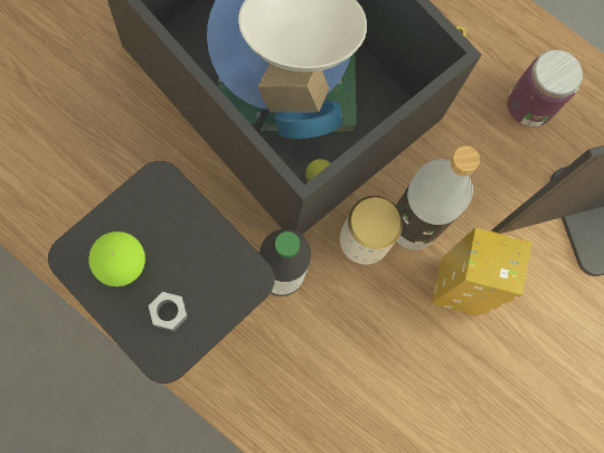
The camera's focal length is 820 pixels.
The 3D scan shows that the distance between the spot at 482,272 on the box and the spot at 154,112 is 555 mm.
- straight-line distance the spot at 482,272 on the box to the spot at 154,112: 555 mm
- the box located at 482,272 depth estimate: 1024 mm
